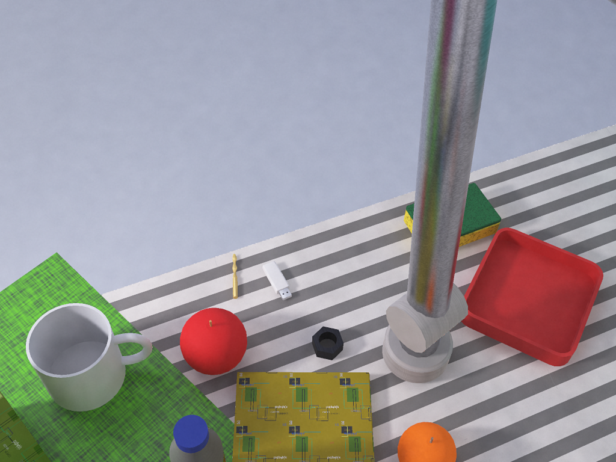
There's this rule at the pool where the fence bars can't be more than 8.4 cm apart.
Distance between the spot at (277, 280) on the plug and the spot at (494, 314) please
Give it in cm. Close to 26.5 centimetres.
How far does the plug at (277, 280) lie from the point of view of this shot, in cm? Approximately 92.9 centimetres.
